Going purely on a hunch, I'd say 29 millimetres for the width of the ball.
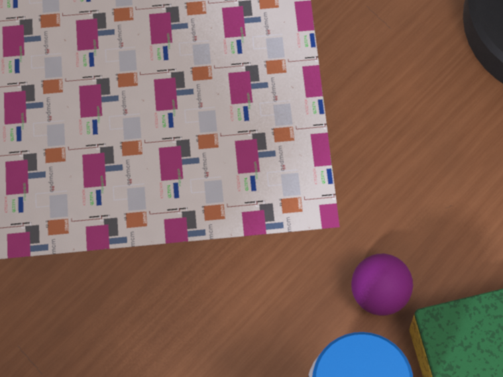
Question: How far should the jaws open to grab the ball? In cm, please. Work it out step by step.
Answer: Depth ~ 88.6 cm
Endpoints: (351, 284), (412, 284)
Apparent span = 412 - 351 = 61 px
Focal length ~ 1390 px
True span = depth * apparent span / focal length = 88.6 * 61 / 1390 = 3.9 cm
